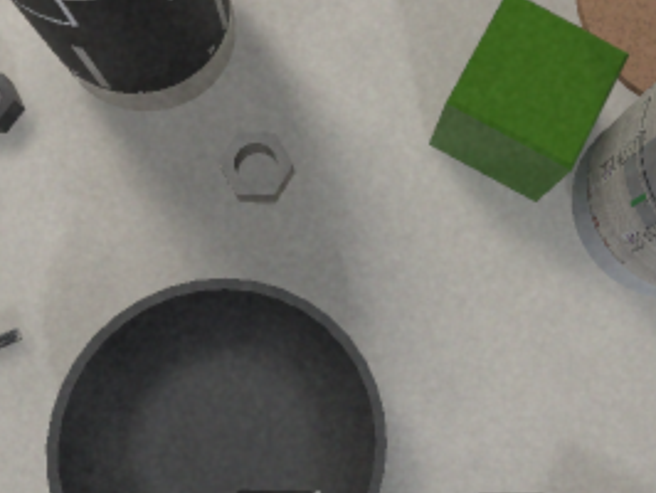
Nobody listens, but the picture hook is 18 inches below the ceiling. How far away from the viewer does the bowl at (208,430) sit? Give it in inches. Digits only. 8.8
